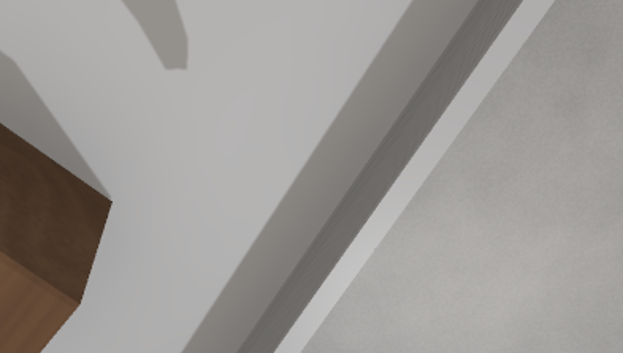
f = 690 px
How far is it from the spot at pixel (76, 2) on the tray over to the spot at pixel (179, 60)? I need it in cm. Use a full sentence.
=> A string stretched from the spot at pixel (76, 2) on the tray to the spot at pixel (179, 60) would measure 3.1 cm.
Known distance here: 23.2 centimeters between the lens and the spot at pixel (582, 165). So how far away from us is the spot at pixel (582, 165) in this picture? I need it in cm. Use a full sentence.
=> The range from the camera to the spot at pixel (582, 165) is 23.2 cm.
